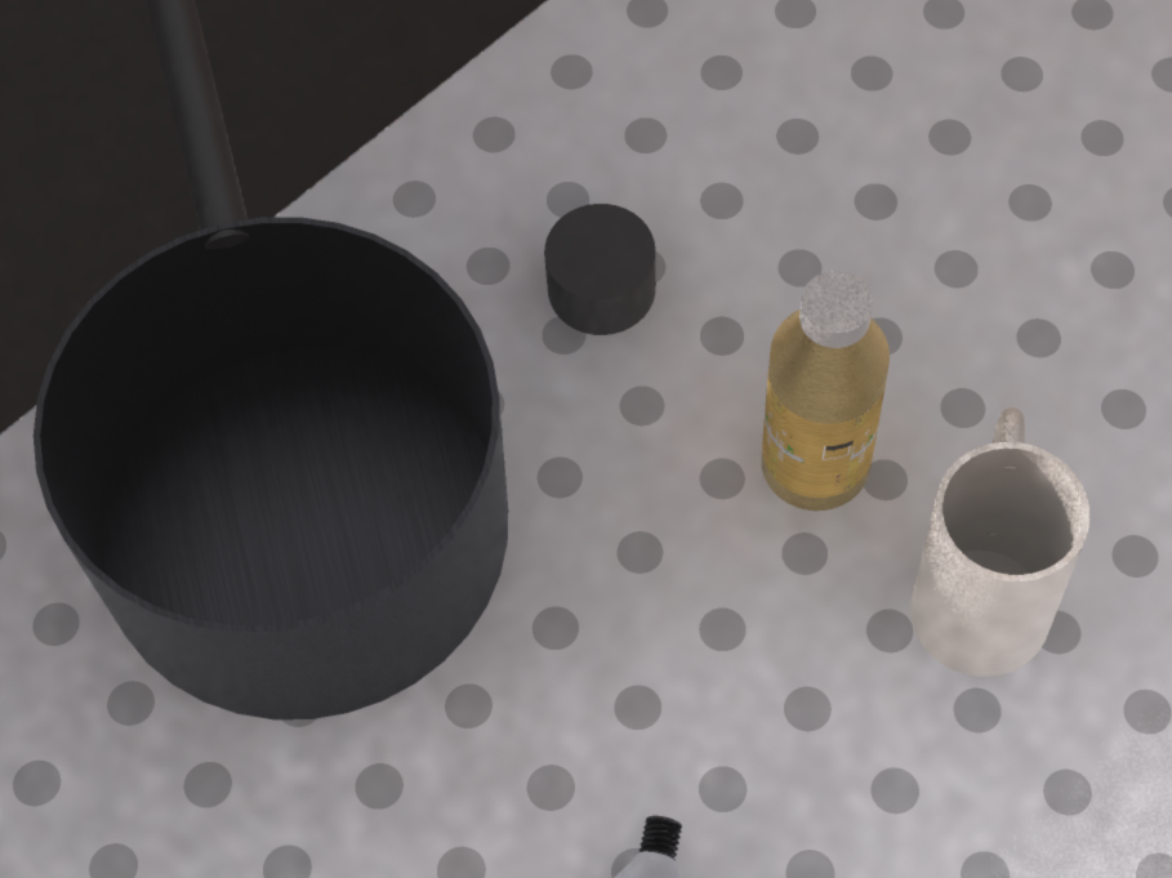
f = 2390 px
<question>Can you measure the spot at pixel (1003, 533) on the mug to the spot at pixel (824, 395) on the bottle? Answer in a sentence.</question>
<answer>A straight line from the spot at pixel (1003, 533) on the mug to the spot at pixel (824, 395) on the bottle would be 12.5 cm long.</answer>
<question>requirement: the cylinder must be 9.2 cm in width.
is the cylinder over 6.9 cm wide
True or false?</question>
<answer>false</answer>
